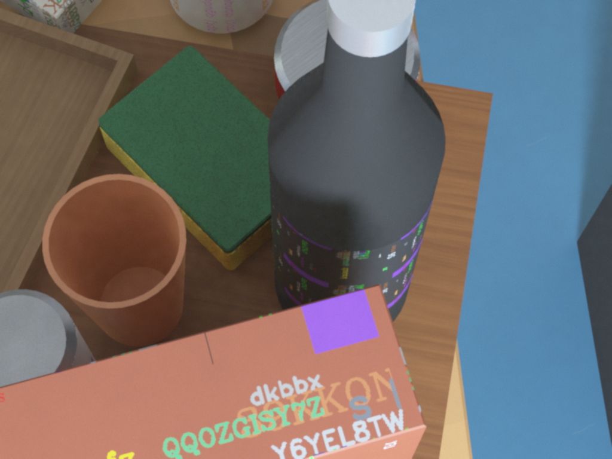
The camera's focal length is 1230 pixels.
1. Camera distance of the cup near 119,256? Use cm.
approximately 67.9 cm
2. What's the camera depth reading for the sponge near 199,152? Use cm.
approximately 68.9 cm
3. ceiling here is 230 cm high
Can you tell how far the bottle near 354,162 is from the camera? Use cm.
approximately 48.8 cm
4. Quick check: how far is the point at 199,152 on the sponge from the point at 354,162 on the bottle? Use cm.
approximately 21.6 cm
